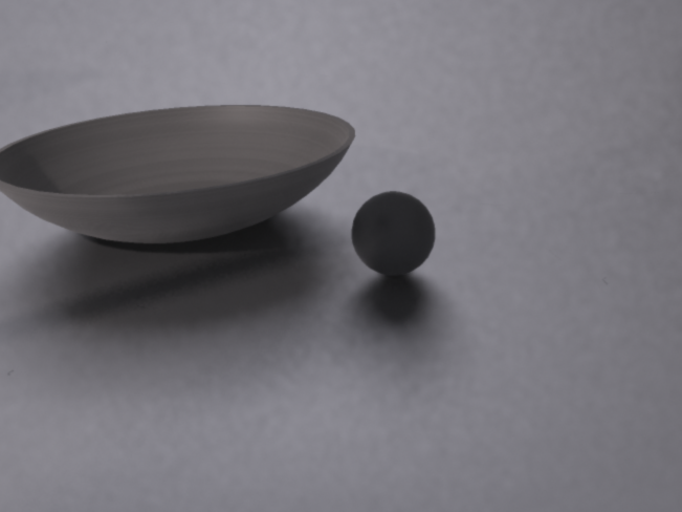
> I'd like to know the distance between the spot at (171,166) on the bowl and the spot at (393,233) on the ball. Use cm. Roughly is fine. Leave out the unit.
20
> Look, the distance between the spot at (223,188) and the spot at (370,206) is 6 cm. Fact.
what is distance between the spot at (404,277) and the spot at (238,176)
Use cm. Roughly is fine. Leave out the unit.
16
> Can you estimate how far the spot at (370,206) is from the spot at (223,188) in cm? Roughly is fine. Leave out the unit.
6
